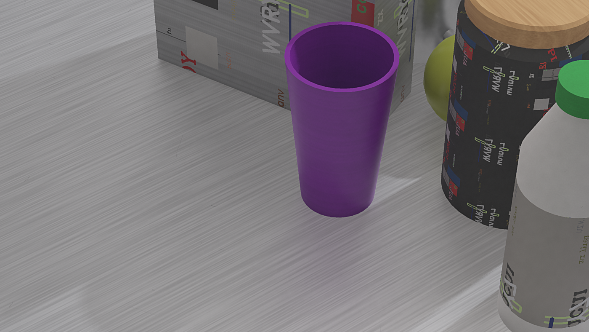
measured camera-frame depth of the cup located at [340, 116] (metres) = 0.764
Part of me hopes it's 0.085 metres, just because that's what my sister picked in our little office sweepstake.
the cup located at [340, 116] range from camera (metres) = 0.764
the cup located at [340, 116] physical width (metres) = 0.057
